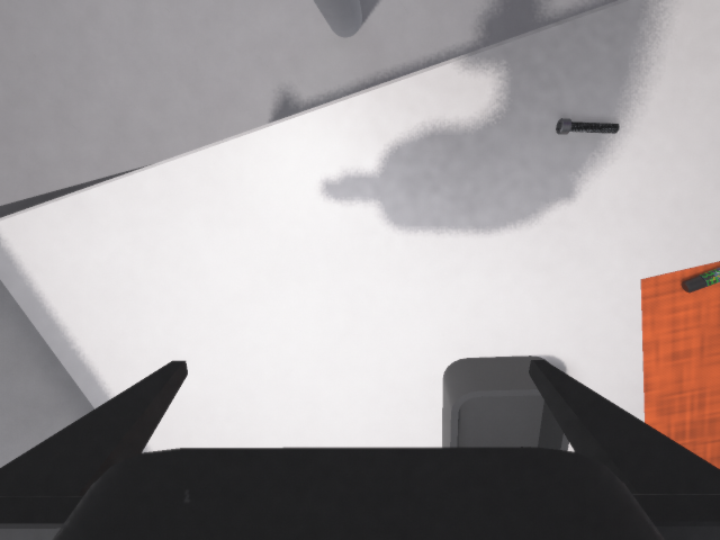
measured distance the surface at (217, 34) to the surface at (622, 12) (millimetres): 1108
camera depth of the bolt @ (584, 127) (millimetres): 241
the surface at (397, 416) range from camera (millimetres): 347
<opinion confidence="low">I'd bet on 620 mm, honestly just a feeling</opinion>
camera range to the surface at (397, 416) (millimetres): 347
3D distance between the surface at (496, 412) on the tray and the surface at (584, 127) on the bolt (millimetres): 231
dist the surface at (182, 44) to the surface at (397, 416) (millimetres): 1164
